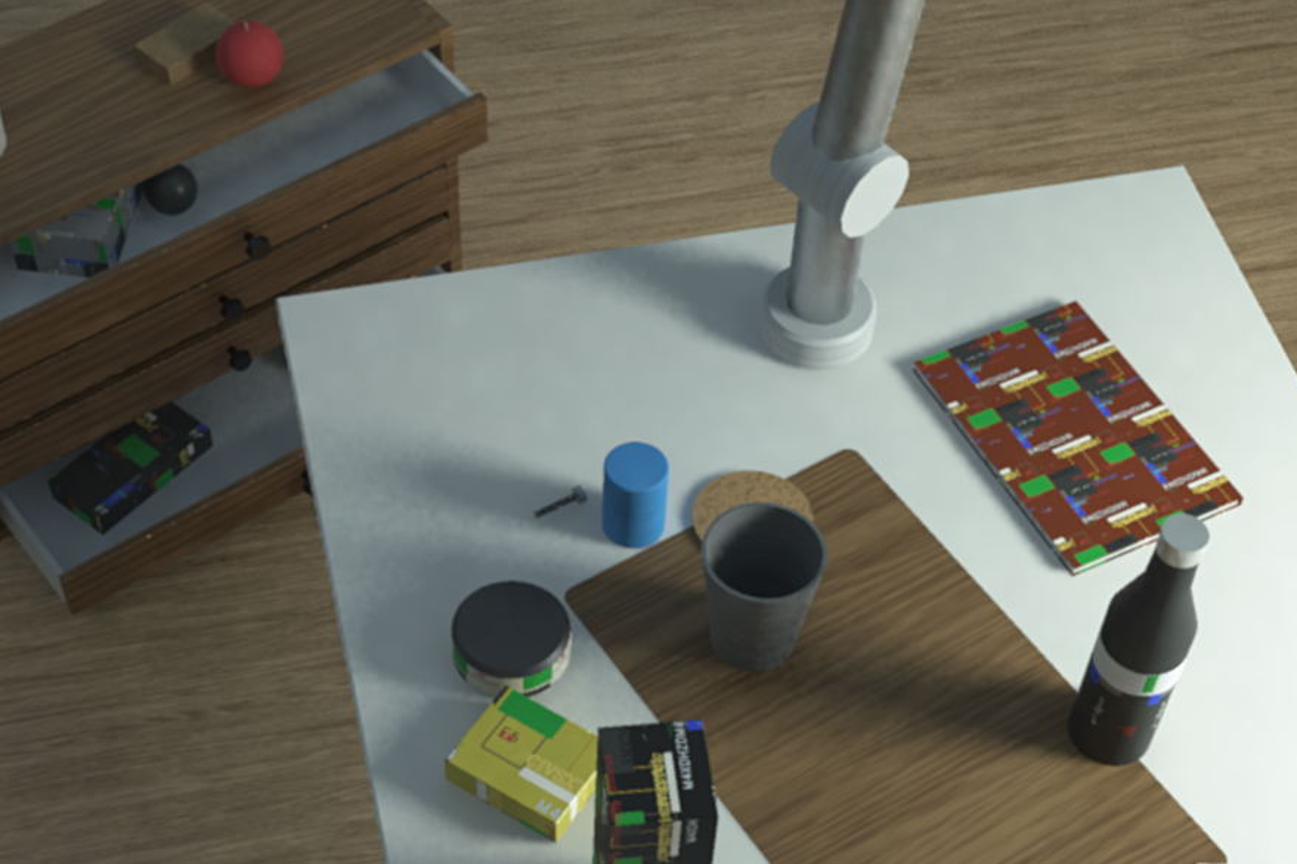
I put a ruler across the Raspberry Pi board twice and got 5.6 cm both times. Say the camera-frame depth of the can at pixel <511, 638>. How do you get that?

Physical size ≈ 8.2 cm
Opposite edges: (452, 638), (569, 638)
Size in pixels = 569 − 452 = 117 px
Focal length ≈ 2220 px
Distance from the camera = focal length × physical size / size in pixels = 2220 × 8.2 / 117 = 155.6 cm
